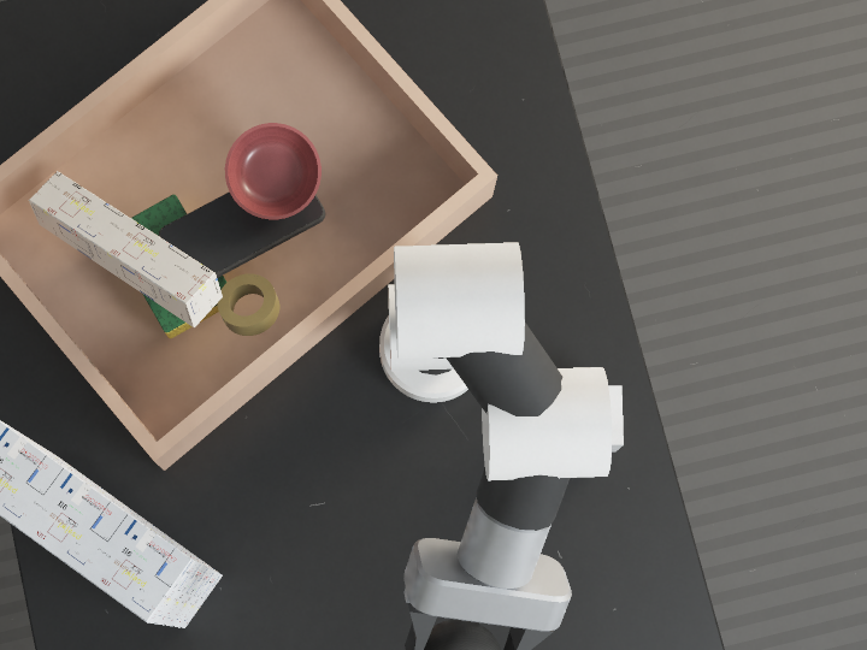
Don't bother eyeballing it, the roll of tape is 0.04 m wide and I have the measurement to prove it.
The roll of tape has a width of 0.04 m.
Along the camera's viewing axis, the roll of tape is 1.24 m out.
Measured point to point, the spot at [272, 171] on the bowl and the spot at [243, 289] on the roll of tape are 0.09 m apart.
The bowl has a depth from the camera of 1.25 m.
